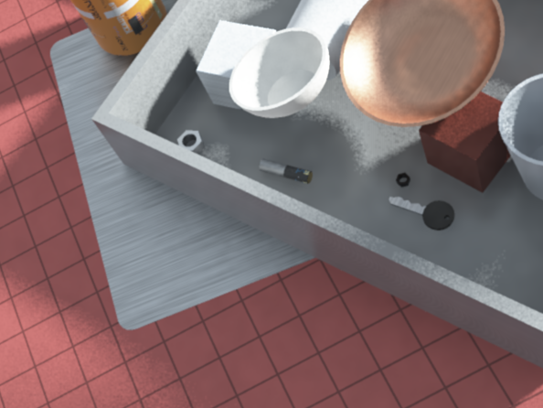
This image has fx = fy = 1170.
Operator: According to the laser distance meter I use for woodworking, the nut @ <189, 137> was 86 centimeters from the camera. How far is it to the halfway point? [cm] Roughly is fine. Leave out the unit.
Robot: 43
